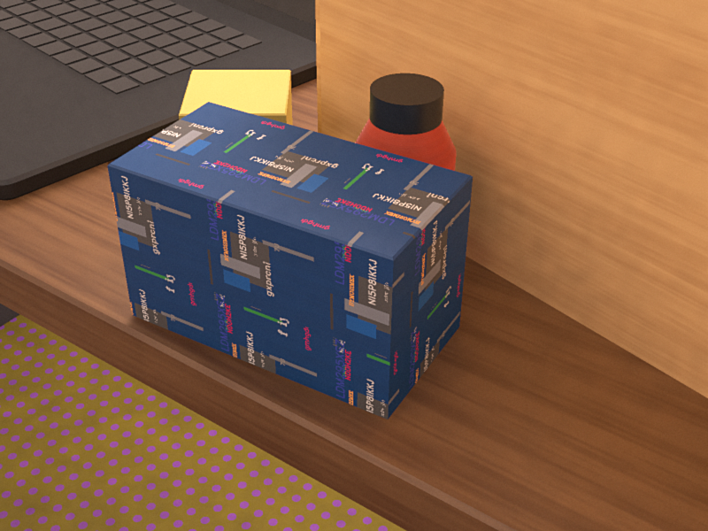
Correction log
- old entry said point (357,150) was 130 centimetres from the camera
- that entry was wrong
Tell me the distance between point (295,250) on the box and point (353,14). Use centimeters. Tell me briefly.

Roughly 15 centimetres in a straight line.

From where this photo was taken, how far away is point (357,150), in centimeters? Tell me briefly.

Roughly 38 centimetres.

